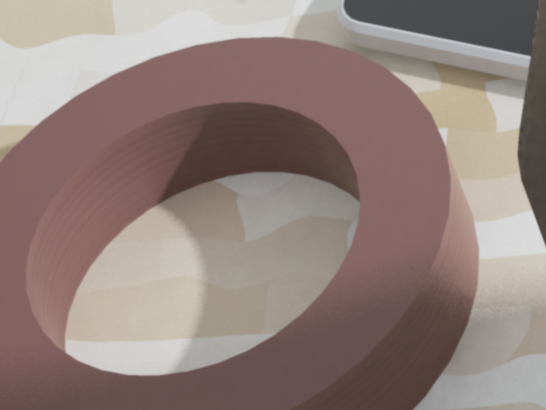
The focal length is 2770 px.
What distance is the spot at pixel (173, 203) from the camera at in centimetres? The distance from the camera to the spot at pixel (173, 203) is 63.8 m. Roughly 63.8 cm. The 63.8 m figure must have the wrong number or unit.
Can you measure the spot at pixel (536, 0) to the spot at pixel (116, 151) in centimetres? 10.2 cm
